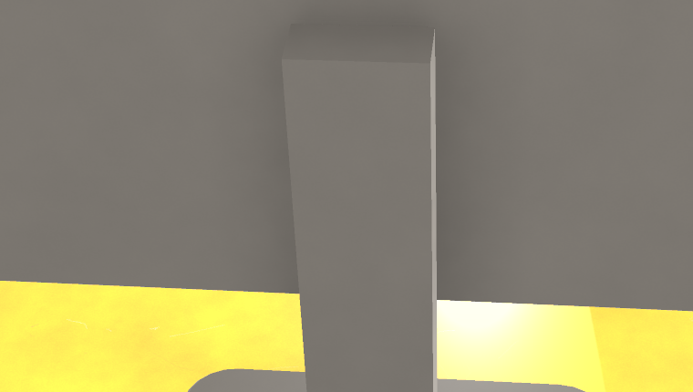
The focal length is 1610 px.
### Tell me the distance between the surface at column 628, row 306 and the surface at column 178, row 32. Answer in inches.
8.8

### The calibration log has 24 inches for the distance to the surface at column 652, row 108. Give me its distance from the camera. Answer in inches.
24

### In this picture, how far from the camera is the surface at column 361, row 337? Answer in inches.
26.1

